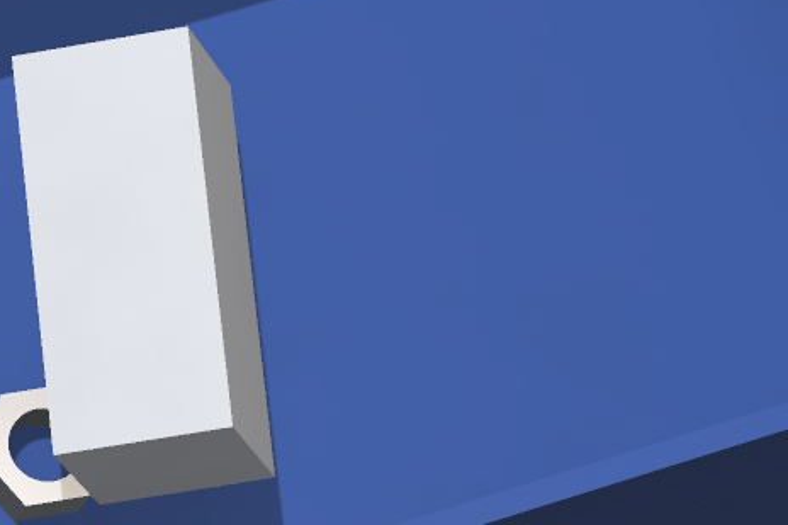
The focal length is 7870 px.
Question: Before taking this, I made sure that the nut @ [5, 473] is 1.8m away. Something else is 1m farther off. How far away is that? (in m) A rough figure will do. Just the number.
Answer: 2.8

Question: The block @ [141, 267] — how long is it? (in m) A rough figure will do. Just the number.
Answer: 0.1

